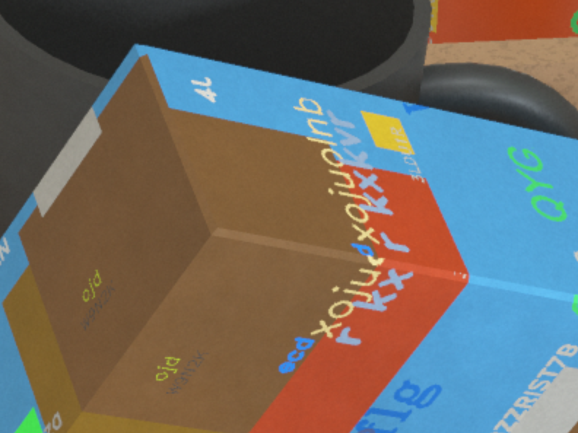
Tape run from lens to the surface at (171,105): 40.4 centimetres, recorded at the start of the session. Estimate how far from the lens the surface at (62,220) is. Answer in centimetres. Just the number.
41.6
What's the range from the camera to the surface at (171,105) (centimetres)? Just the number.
40.4
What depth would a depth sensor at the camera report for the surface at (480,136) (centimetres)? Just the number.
43.2
